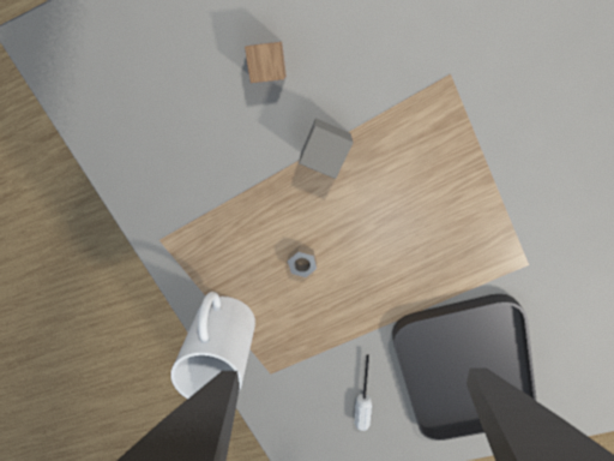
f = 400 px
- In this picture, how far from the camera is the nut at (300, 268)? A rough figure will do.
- 50 centimeters.
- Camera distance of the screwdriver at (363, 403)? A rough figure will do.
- 59 centimeters.
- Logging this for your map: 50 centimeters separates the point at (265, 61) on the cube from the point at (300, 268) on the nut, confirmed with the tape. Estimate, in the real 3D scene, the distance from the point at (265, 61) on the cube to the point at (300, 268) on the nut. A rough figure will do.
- 50 centimeters.
